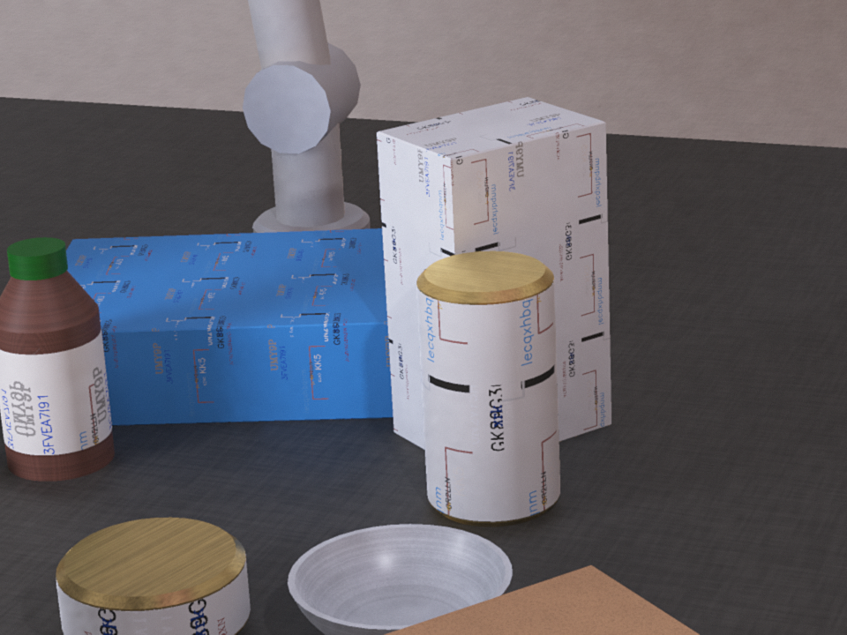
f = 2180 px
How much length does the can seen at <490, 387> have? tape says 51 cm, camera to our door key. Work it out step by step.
Distance: about 105.7 cm
Endpoints: (484, 251), (492, 525)
Apparent size = sqrt((492 - 484)^2 + (525 - 251)^2) = 274 px
Physical size = distance * apparent size / focal length = 105.7 * 274 / 2180 = 13.3 cm
